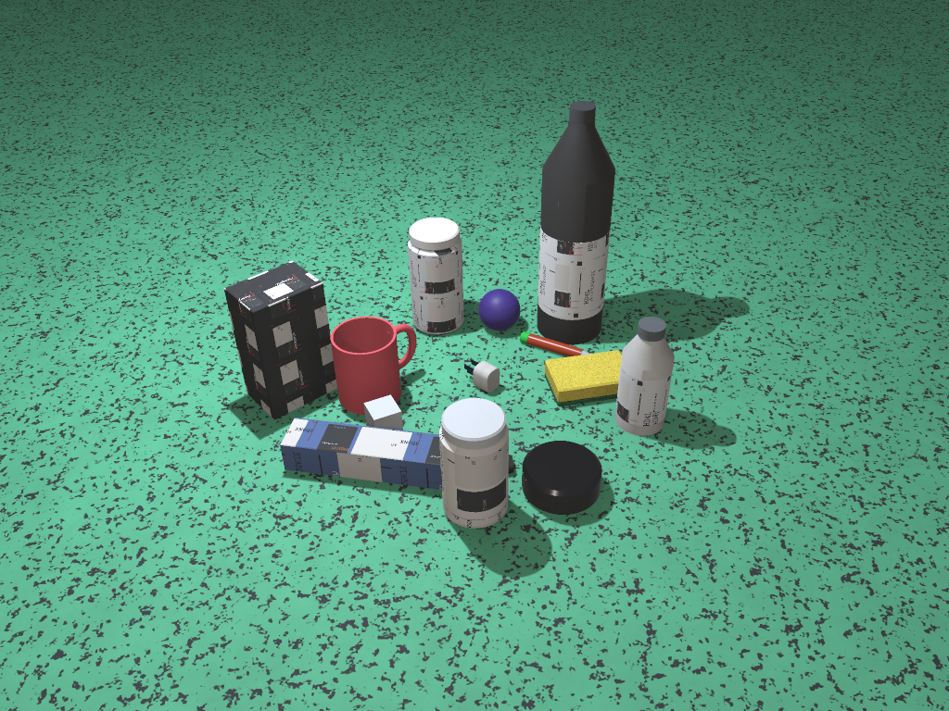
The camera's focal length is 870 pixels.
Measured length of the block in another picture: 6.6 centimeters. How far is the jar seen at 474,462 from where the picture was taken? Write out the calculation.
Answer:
Physical size ≈ 13.6 cm
Endpoints: (474, 398), (474, 528)
Size in pixels = 528 - 398 = 130 px
Depth = focal length × physical size / size in pixels = 870 × 13.6 / 130 = 91.0 cm
